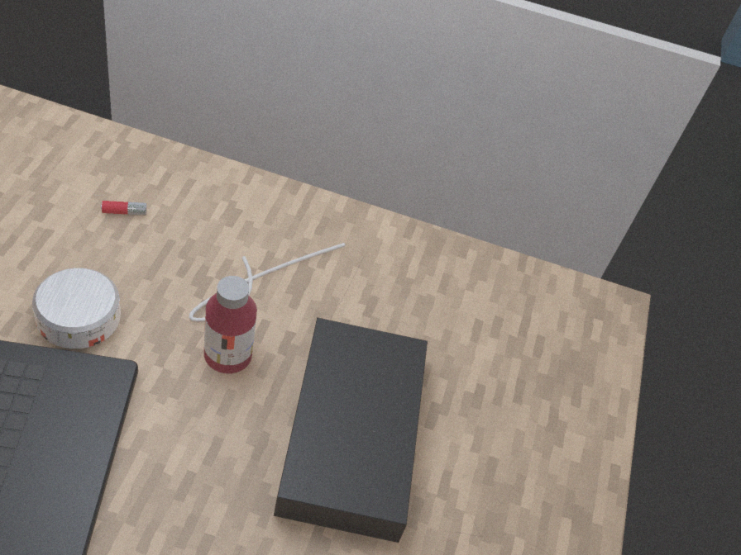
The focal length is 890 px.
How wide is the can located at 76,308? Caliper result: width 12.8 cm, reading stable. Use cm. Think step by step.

True size = 12.8 cm (from the question)
No estimate is needed, so the answer is 12.8 cm.
